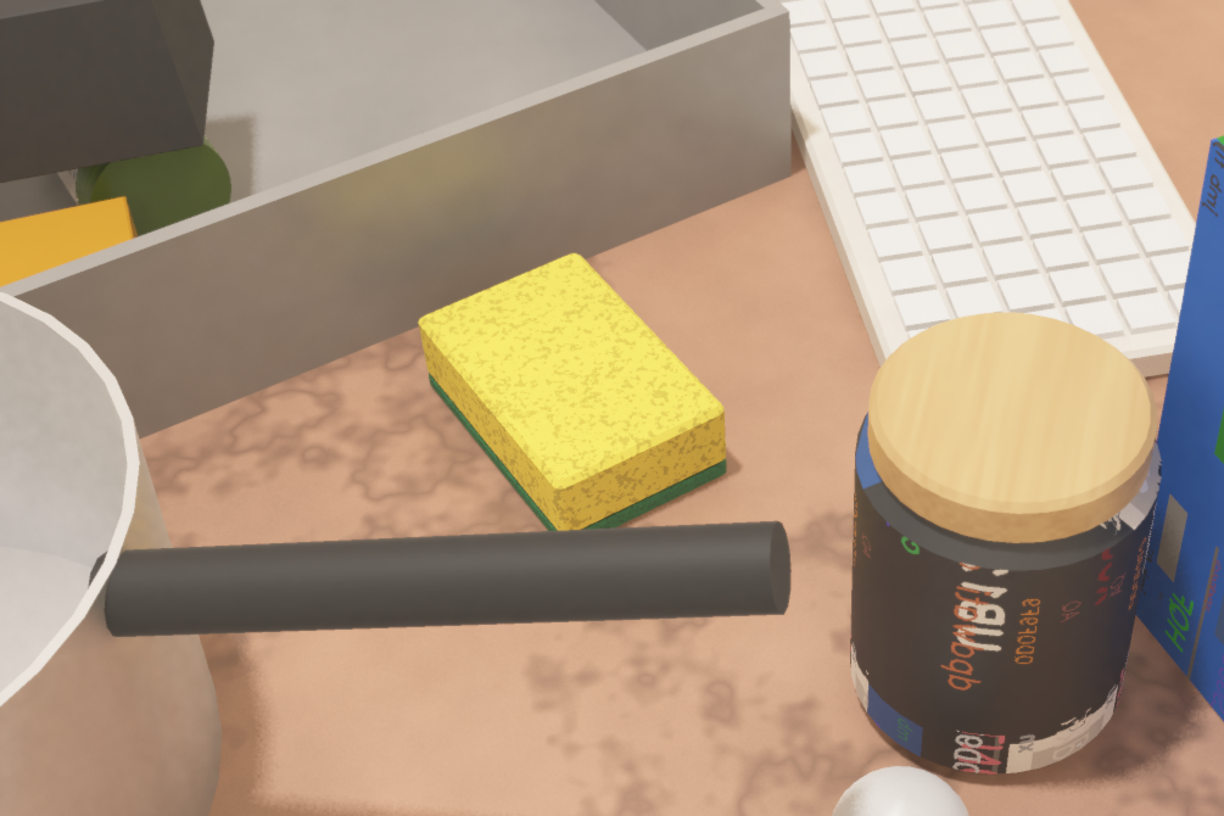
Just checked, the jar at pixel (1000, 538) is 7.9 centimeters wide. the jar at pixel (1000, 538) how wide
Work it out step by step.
Real size ≈ 7.9 cm (as stated)
There's nothing to calculate: the width is 7.9 cm.
